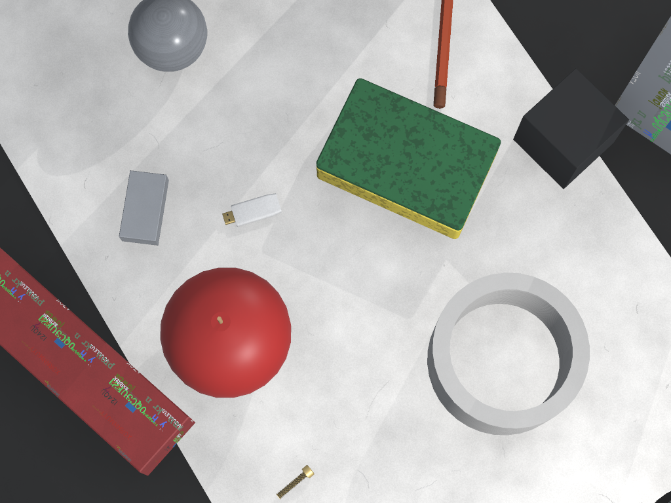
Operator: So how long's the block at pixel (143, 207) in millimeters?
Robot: About 48 mm.
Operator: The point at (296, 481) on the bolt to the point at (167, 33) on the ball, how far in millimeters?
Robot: About 302 mm.
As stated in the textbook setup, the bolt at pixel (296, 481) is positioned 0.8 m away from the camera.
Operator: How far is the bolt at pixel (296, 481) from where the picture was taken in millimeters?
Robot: 800 mm.
